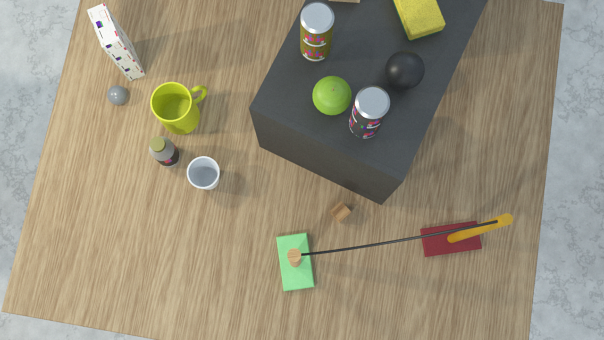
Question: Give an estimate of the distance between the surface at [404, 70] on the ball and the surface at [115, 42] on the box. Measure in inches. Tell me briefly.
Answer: About 22.2 inches apart.

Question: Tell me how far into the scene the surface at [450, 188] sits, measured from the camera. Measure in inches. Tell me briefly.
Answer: Somewhere near 55.1 inches.

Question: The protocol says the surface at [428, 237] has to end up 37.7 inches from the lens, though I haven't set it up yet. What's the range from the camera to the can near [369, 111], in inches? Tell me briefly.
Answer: Its depth is about 38.5 inches.

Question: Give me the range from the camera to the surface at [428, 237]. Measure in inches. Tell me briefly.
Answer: The depth is 53.8 inches.

